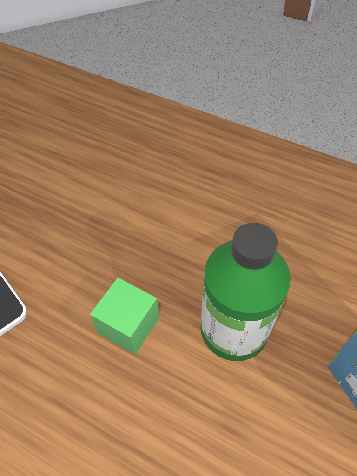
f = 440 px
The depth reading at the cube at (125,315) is 381 millimeters.
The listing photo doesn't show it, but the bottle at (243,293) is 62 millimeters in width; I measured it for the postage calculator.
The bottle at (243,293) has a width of 62 millimeters.
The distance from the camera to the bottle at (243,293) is 308 millimeters.
